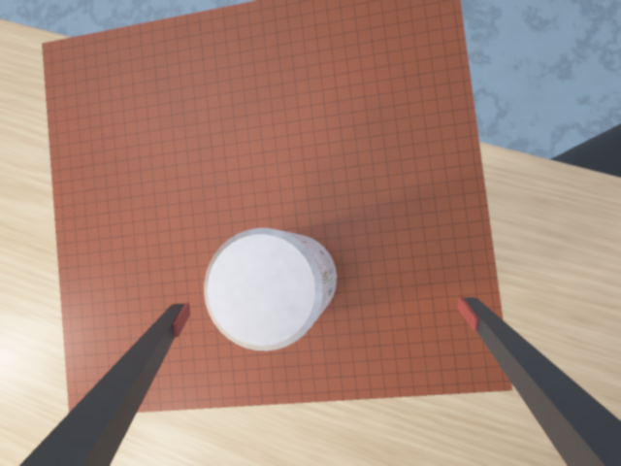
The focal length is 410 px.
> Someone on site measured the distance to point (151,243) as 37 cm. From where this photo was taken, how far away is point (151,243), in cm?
37 cm.
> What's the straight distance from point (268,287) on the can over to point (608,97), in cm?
Approx. 118.1 cm.
